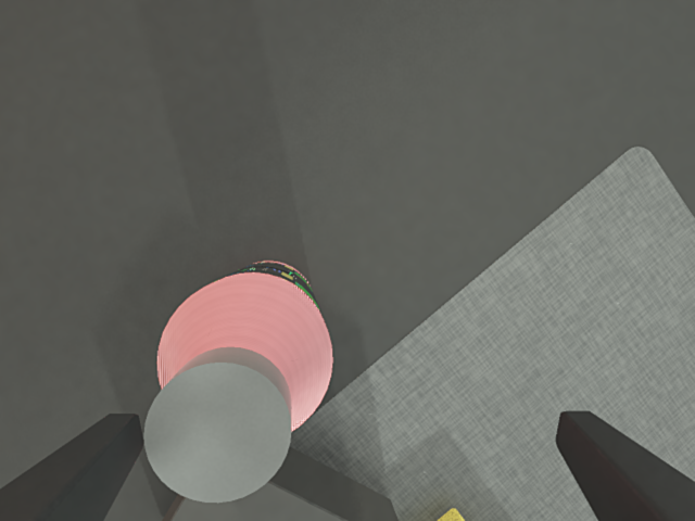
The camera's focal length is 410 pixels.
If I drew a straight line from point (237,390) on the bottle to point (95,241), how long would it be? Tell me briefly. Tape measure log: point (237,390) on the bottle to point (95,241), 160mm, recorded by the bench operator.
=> 160mm
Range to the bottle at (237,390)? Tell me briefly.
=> That's 68mm.
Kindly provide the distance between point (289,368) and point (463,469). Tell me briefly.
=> 174mm
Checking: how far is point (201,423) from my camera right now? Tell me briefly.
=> It's 67mm away.
